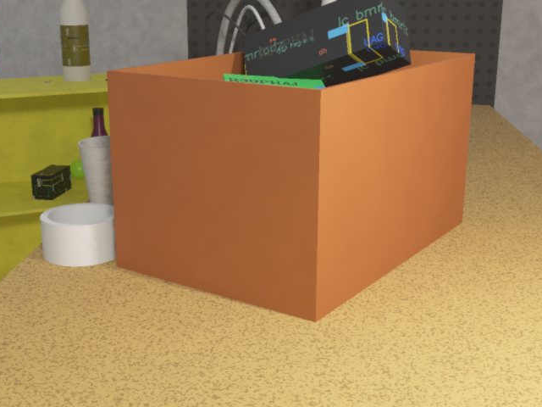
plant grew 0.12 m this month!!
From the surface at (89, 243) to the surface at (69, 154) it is 1.521 m.
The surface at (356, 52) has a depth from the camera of 0.898 m.
